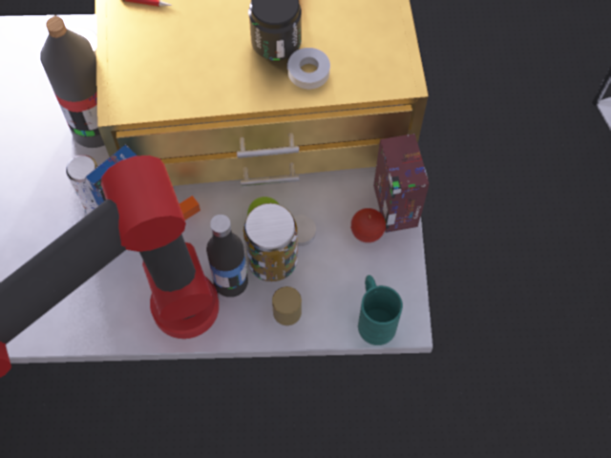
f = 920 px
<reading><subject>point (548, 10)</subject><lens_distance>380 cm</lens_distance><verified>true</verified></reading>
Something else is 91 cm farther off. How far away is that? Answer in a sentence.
That would be 471 cm.
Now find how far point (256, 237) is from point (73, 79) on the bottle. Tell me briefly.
Straight line: 50 cm.
